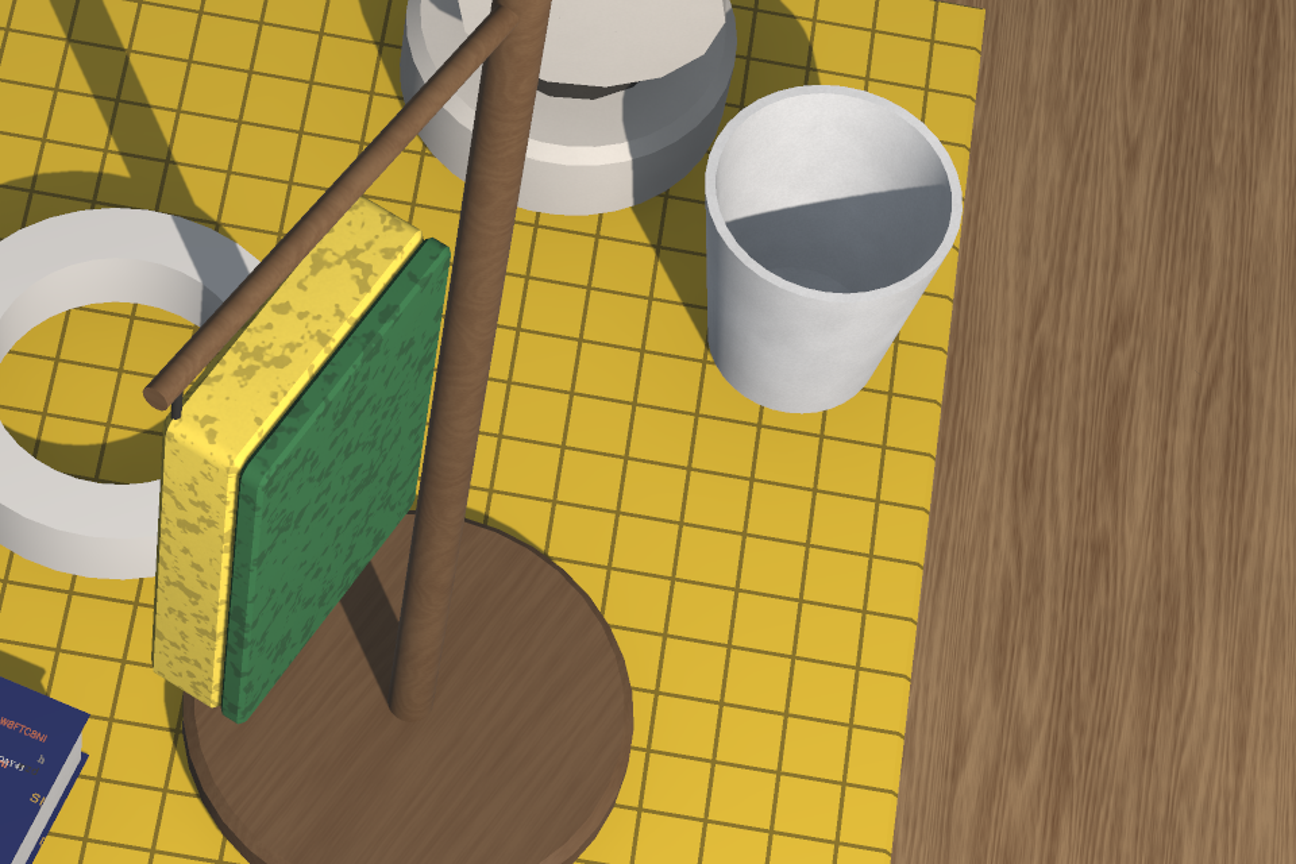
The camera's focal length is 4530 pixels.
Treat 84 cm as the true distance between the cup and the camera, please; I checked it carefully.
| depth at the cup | 84 cm |
